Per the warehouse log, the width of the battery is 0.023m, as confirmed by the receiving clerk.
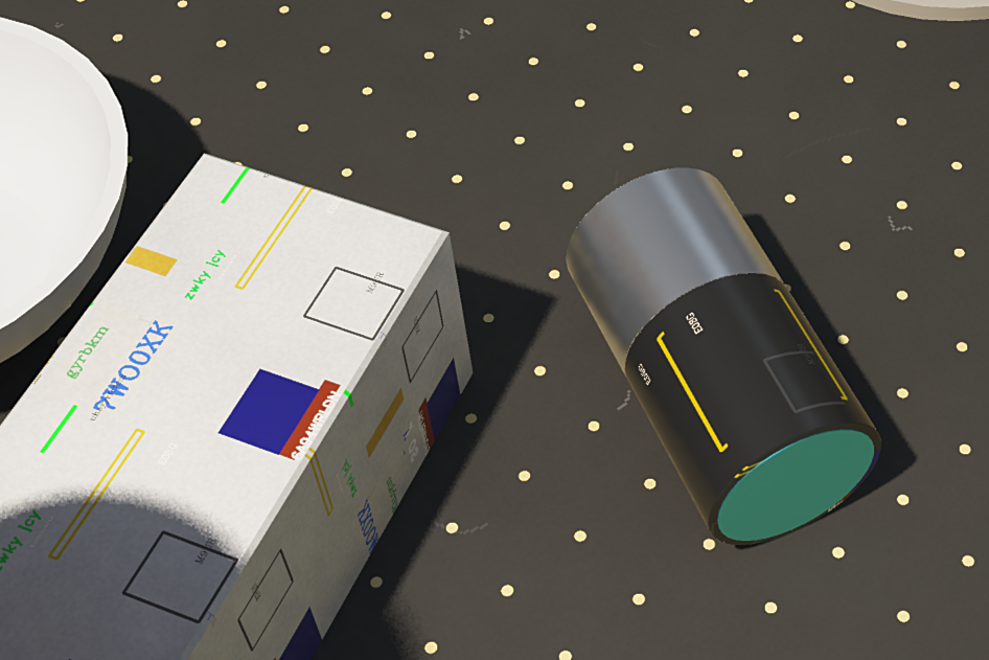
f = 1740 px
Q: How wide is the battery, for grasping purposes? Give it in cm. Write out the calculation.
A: True span = 2.3 cm, as given
No estimate is needed, so the answer is 2.3 cm.
